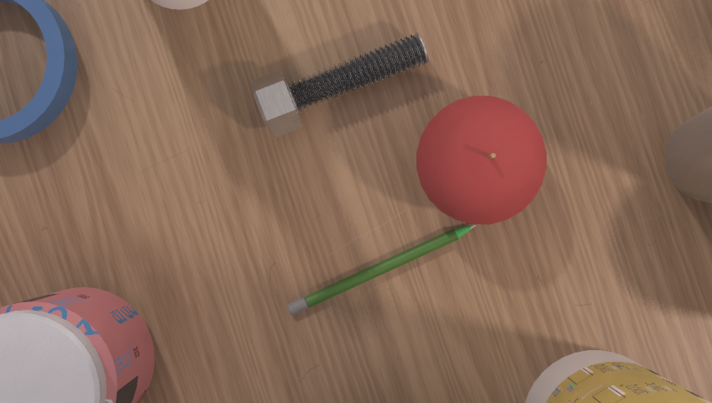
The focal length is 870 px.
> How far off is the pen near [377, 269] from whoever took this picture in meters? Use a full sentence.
Measured from the camera, the pen near [377, 269] is 0.516 m away.
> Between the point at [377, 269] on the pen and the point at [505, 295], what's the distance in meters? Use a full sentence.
Measured in 3D, the distance from the point at [377, 269] on the pen to the point at [505, 295] is 0.079 m.
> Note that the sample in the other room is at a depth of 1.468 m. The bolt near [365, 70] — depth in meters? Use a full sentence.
The bolt near [365, 70] has a depth from the camera of 0.501 m.
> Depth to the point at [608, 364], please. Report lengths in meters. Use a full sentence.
Measured from the camera, the point at [608, 364] is 0.475 m away.
